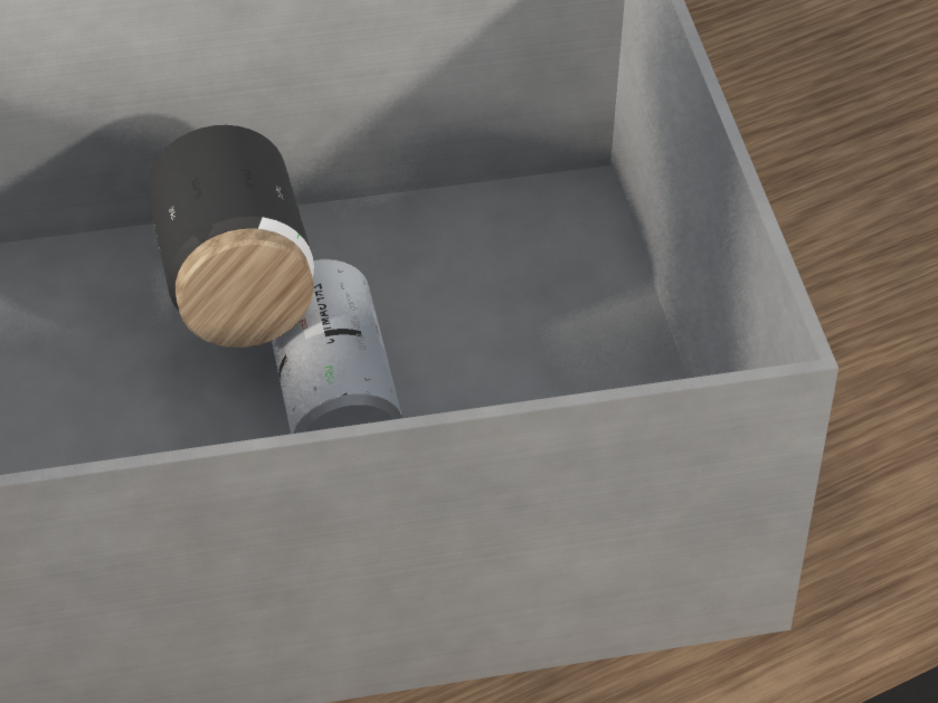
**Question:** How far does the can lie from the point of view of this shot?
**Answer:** About 1.54 m.

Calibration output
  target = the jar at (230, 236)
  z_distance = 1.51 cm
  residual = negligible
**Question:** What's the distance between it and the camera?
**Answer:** Roughly 1.51 m. The 1.51 cm figure must have the wrong number or unit.

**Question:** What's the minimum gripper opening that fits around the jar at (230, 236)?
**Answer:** It measures about 0.09 m.

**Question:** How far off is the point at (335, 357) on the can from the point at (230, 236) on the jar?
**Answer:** Looks like 0.1 m.

